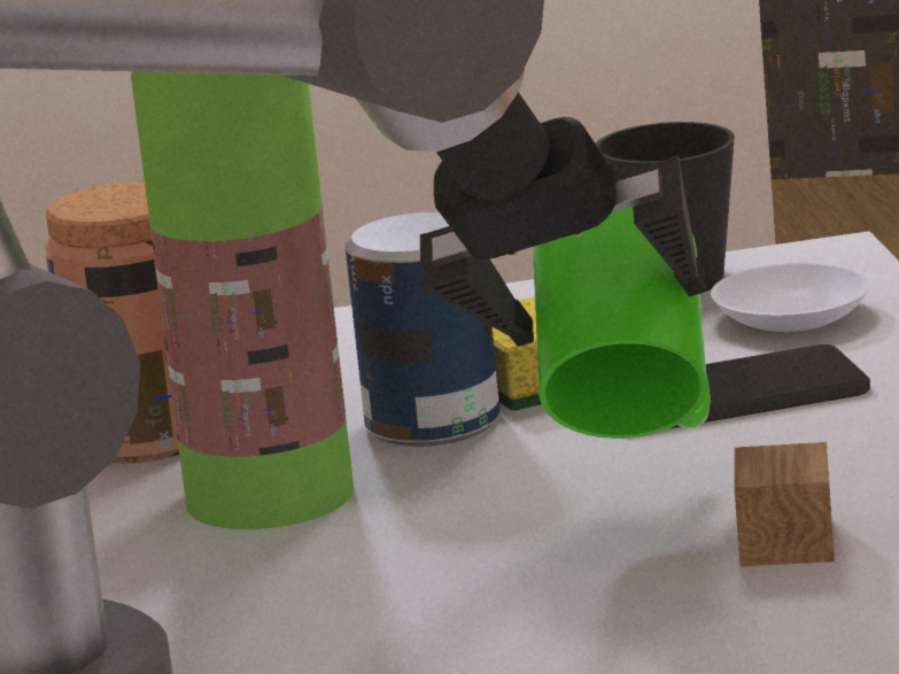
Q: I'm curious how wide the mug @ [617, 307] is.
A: 0.08 metres
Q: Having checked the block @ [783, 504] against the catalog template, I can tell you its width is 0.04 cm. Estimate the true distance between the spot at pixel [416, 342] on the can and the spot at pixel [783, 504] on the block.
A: 0.26 metres
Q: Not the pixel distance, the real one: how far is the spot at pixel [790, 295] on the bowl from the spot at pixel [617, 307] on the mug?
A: 0.36 metres
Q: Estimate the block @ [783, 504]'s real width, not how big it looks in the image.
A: About 0.04 metres, going by the photo. Is 0.04 cm a typo?
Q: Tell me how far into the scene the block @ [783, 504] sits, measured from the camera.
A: 1.65 metres
